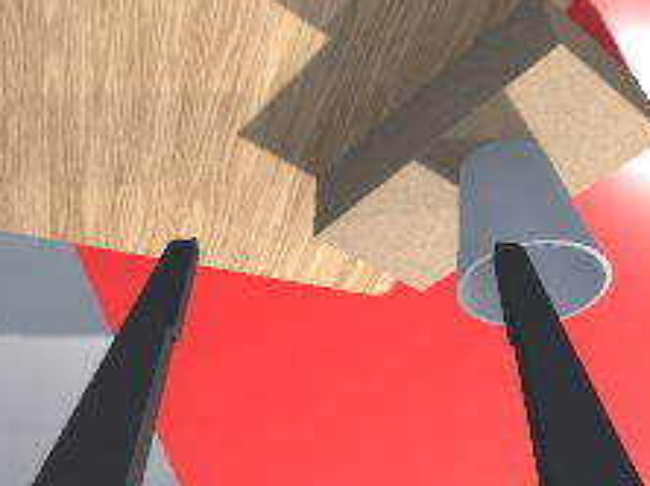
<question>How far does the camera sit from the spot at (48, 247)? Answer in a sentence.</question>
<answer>Seen from the camera, the spot at (48, 247) lies at a depth of 1675 mm.</answer>
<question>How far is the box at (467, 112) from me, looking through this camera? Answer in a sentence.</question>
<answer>In camera coordinates, the box at (467, 112) has a depth of 344 mm.</answer>
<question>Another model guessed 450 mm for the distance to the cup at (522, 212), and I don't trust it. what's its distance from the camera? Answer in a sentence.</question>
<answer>Measured from the camera, the cup at (522, 212) is 312 mm away.</answer>
